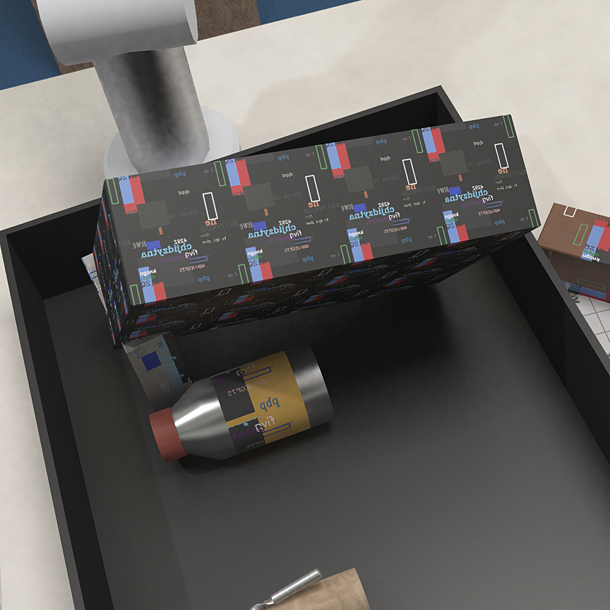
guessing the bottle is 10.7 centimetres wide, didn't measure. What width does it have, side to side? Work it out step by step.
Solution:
Depth: about 59.7 cm
Endpoints: (226, 371), (253, 448)
Span in the image = sqrt((253 - 226)^2 + (448 - 371)^2) = 82 px
Focal length: about 1030 px
Actual span = depth * span in the image / focal length = 59.7 * 82 / 1030 = 4.8 cm
